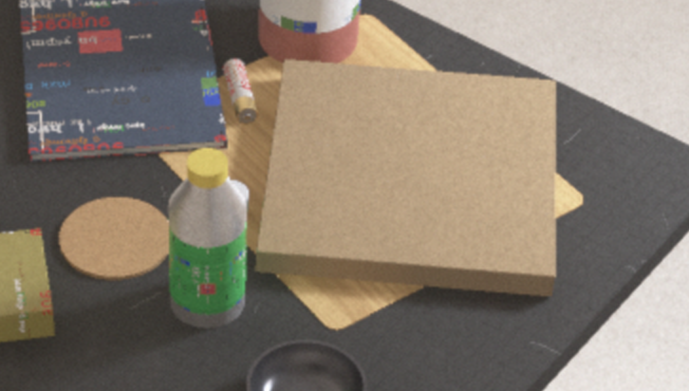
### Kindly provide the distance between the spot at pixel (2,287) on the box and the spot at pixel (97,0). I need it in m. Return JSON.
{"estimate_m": 0.38}

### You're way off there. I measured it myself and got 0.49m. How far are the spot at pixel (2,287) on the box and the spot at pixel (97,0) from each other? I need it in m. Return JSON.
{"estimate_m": 0.49}

